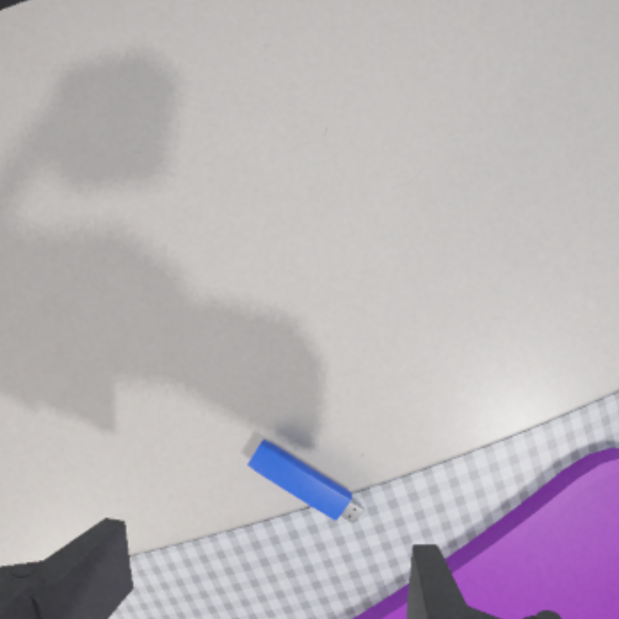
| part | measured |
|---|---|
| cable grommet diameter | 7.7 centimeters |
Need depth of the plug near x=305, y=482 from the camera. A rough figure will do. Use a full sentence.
Measured from the camera, the plug near x=305, y=482 is 18 centimeters away.

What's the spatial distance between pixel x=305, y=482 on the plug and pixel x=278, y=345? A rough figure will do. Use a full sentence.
The Euclidean distance from pixel x=305, y=482 on the plug to pixel x=278, y=345 measures 5 centimeters.

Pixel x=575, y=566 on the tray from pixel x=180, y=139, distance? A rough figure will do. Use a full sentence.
A string stretched from pixel x=575, y=566 on the tray to pixel x=180, y=139 would measure 25 centimeters.

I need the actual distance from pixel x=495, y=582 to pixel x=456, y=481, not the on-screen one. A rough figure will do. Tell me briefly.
Straight-line distance, pixel x=495, y=582 to pixel x=456, y=481: 5 centimeters.

